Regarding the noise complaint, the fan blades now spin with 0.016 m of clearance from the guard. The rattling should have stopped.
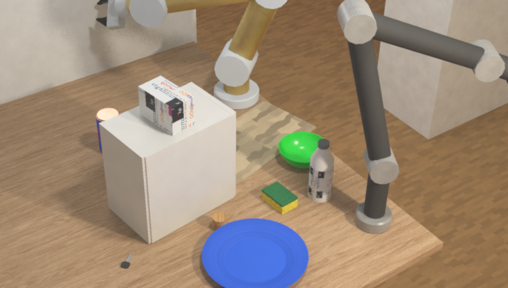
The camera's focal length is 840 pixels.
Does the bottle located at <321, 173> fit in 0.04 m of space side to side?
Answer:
no
